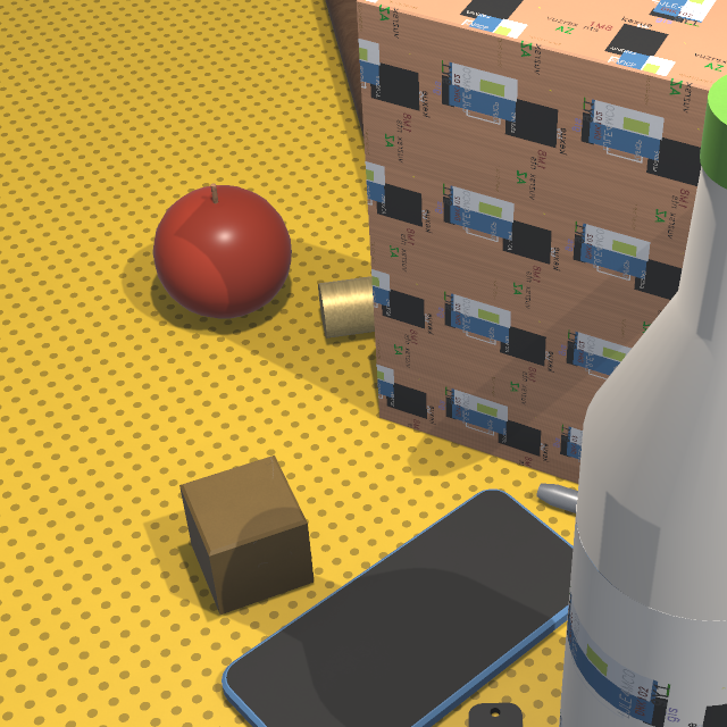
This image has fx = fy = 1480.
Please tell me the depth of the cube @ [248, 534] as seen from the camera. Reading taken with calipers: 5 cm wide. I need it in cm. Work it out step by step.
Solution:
Real size ≈ 5.0 cm (given)
Opposite edges: (195, 551), (302, 514)
Size in the image = √((302 - 195)² + (551 - 514)²) = 113 px
Depth = focal length · real size / size in the image = 1480 · 5.0 / 113 = 65.5 cm
